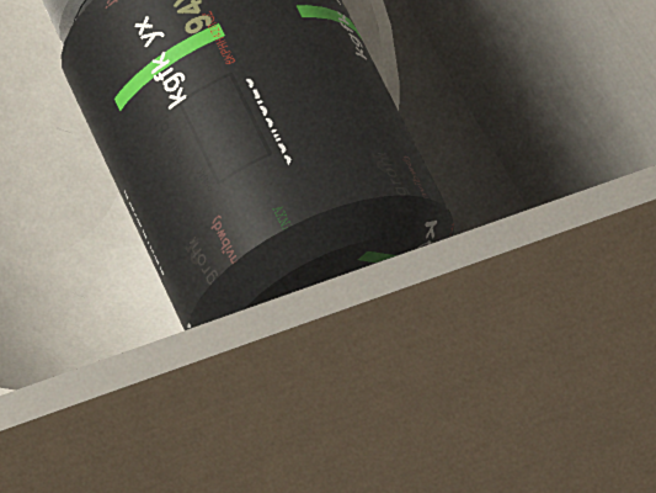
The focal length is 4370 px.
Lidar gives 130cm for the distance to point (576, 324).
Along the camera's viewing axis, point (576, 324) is 130cm out.
